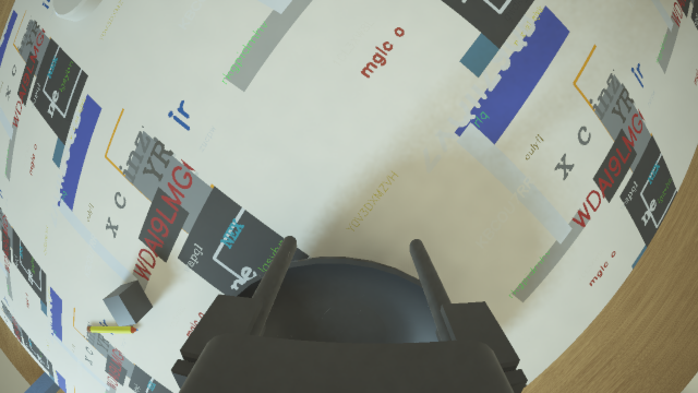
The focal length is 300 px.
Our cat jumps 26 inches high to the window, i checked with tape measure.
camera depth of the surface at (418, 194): 7.8 inches
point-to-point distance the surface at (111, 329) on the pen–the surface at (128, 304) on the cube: 3.8 inches
